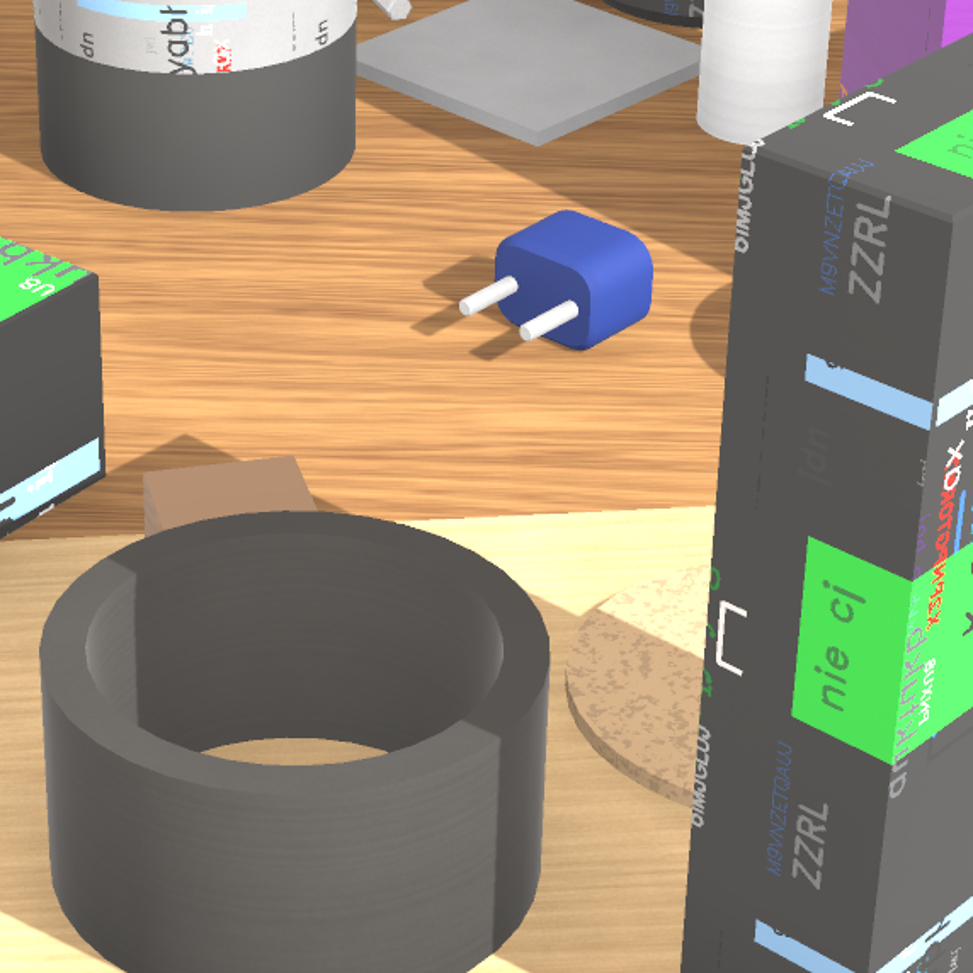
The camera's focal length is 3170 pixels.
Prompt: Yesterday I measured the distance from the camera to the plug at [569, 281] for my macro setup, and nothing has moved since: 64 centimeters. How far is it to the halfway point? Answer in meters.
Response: 0.32

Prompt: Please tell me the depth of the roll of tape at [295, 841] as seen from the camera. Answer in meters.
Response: 0.453

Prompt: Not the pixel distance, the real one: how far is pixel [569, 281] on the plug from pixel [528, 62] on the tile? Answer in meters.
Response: 0.141

